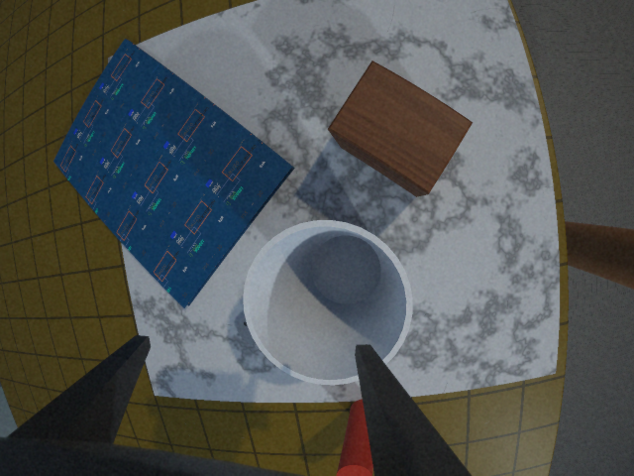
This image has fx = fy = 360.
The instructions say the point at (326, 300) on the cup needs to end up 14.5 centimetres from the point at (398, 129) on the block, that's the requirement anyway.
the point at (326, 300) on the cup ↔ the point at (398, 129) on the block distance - 13.9 centimetres
